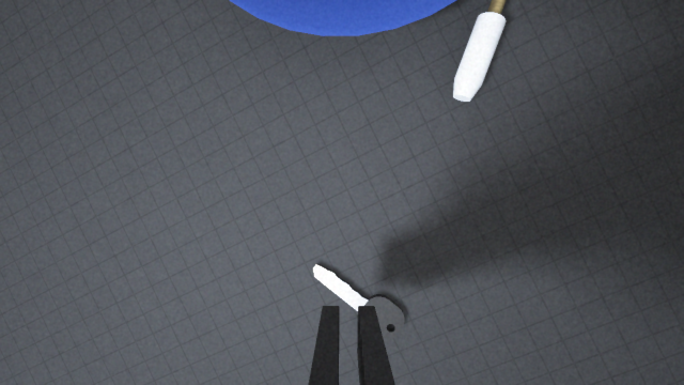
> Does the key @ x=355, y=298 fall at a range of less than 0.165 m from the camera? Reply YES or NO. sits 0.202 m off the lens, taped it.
NO
